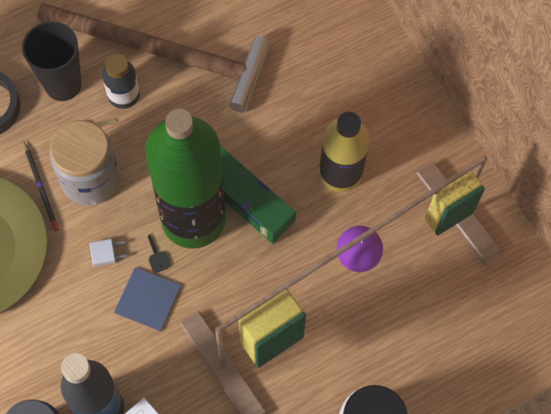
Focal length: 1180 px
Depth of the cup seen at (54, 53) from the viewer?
Approximately 1.64 metres
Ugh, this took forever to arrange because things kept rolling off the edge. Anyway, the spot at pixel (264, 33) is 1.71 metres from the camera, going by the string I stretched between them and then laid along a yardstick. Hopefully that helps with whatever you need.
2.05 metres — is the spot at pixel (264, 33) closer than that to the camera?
Yes
